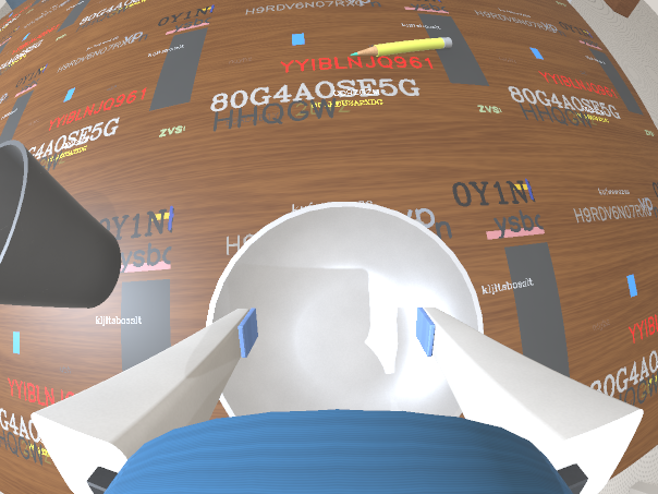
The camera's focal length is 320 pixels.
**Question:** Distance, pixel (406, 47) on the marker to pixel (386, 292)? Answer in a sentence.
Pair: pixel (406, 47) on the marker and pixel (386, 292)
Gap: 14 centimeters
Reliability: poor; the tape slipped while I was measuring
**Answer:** Taking depth into account, pixel (406, 47) on the marker and pixel (386, 292) are 21.6 centimeters apart.

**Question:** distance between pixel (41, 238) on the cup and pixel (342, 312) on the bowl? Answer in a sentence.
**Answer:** From pixel (41, 238) on the cup to pixel (342, 312) on the bowl it is 16.7 centimeters.

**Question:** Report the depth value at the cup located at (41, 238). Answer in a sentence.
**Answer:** The camera is separated from the cup located at (41, 238) by 11.1 centimeters.

